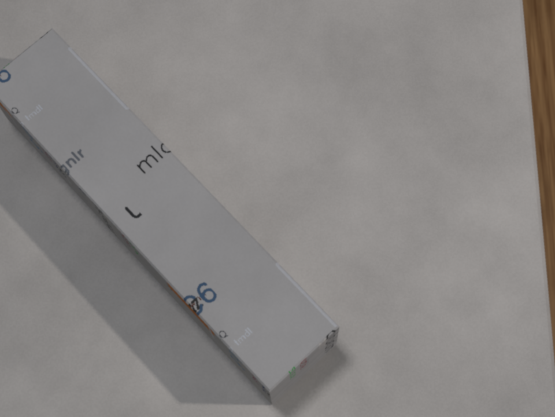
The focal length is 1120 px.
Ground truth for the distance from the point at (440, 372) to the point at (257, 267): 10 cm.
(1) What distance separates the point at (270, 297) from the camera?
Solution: 46.7 cm
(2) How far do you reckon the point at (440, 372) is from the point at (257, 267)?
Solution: 10 cm
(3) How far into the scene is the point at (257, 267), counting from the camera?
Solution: 47.1 cm
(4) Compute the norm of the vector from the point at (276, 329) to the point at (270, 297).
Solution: 1.3 cm
